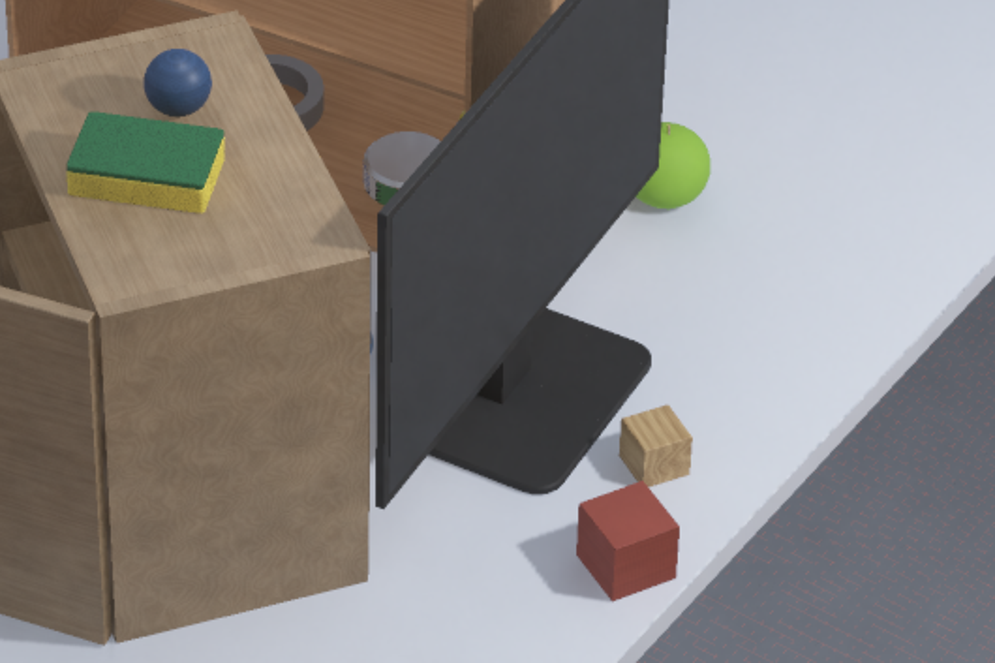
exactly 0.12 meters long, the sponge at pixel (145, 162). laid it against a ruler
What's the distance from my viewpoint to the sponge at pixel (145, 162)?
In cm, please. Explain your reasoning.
Real size = 12.0 cm (from the question)
Edges: (72, 152), (219, 172)
Size in the image = sqrt((219 - 72)^2 + (172 - 152)^2) = 148 px
Focal length: about 4020 px
Distance from the camera = focal length * real size / size in the image = 4020 * 12.0 / 148 = 325.9 cm
